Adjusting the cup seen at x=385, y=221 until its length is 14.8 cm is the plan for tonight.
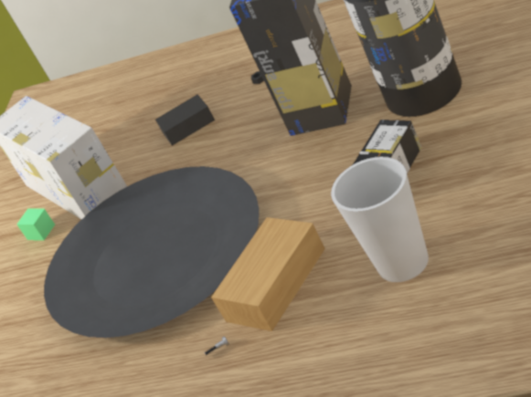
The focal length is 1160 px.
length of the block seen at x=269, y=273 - 11.9 cm
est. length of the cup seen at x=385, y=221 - 11.8 cm
